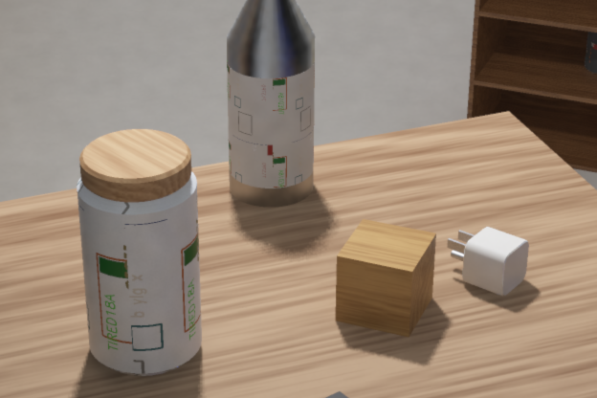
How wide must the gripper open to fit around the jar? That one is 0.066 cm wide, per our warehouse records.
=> About 0.066 m, going by the photo. Is 0.066 cm a typo?
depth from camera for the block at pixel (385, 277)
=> Roughly 0.927 m.
